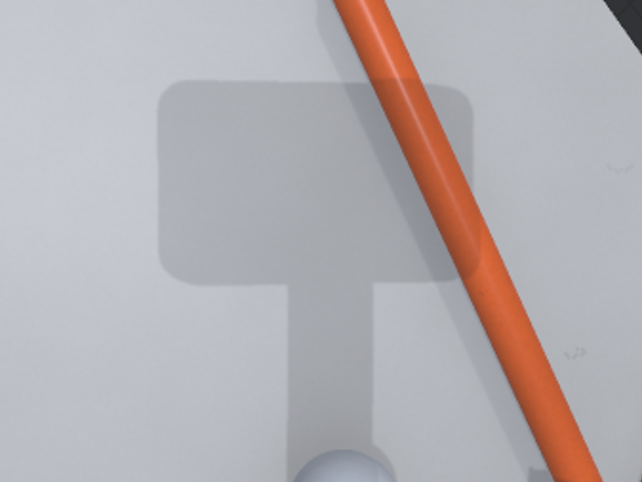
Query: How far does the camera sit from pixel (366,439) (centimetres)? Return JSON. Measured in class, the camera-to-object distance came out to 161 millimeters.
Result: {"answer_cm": 16.1}
